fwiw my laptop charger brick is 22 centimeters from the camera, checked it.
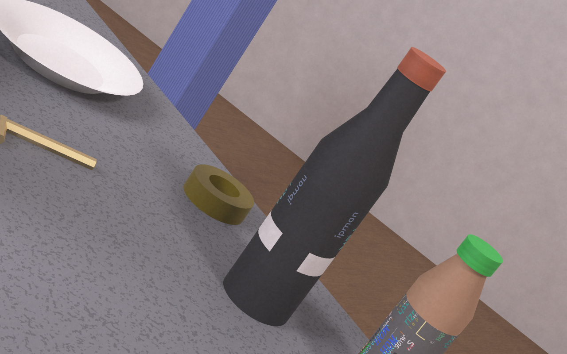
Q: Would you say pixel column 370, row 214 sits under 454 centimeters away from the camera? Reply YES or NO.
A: YES
